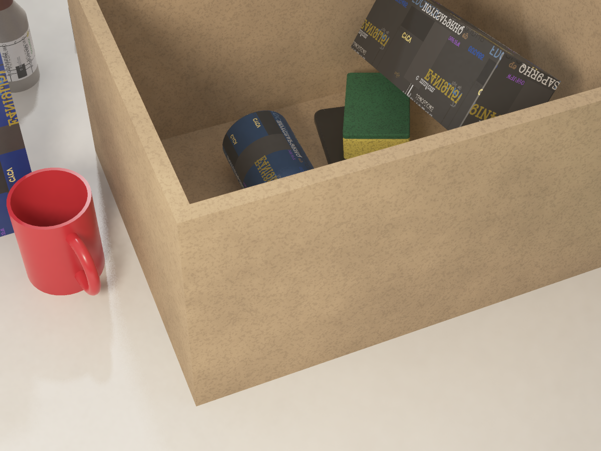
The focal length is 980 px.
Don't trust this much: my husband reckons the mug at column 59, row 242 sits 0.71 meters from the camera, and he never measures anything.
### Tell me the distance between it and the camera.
0.78 meters

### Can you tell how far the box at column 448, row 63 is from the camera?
0.799 meters

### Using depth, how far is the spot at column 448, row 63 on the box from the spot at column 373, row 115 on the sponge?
0.133 meters

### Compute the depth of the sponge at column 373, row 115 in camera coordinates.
0.918 meters

